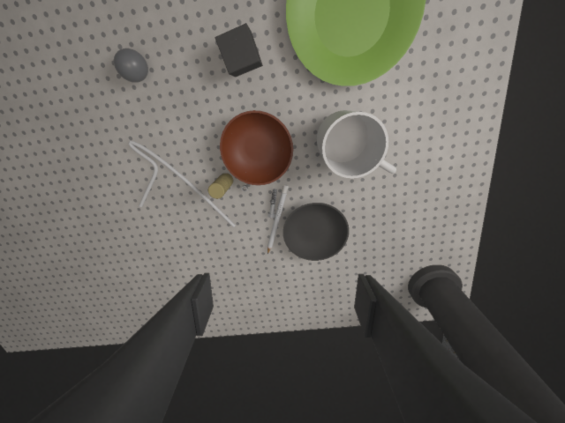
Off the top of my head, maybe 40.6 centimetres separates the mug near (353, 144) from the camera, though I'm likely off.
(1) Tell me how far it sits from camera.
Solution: 37.6 centimetres
